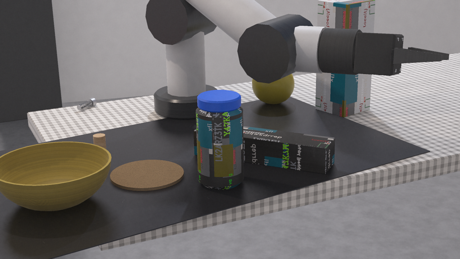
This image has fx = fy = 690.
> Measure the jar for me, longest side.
around 12.9 cm
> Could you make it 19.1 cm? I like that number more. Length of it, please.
Roughly 12.9 cm at its longest.
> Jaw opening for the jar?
It's about 6 cm across.
